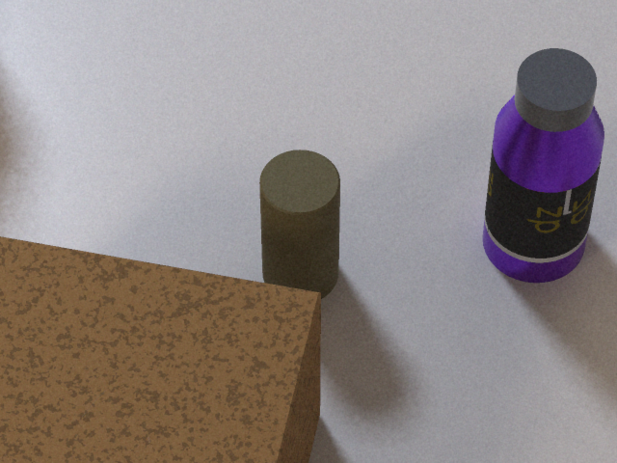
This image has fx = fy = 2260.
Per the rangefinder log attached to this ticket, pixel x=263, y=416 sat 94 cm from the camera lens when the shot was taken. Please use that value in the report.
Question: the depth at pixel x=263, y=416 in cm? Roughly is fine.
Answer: 94 cm

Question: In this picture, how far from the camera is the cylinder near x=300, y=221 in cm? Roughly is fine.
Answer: 104 cm

